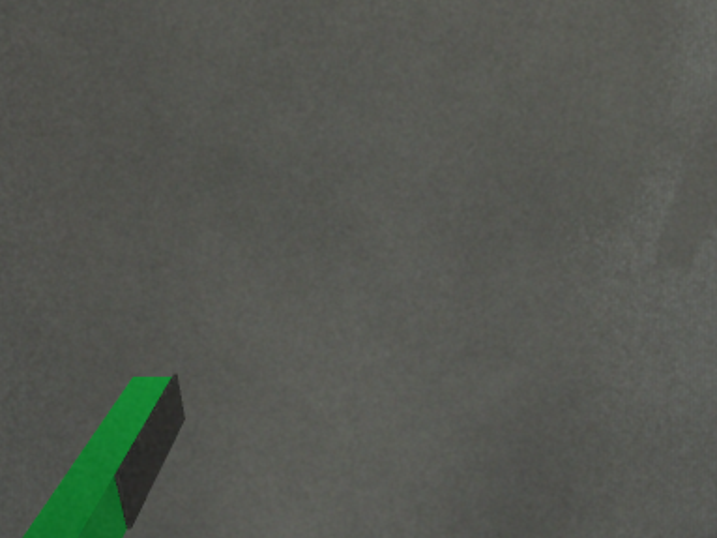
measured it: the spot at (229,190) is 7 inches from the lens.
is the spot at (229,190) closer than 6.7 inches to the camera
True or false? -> False.
